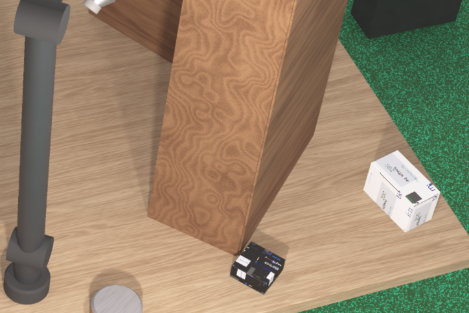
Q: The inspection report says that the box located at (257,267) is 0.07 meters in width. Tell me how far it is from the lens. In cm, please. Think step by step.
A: Real size ≈ 7.0 cm, as given
Edges: (238, 257), (276, 278)
Size in pixels = √((276 − 238)² + (278 − 257)²) = 43 px
Focal length ≈ 1700 px
Distance = focal length × real size / size in pixels = 1700 × 7.0 / 43 = 276.7 cm
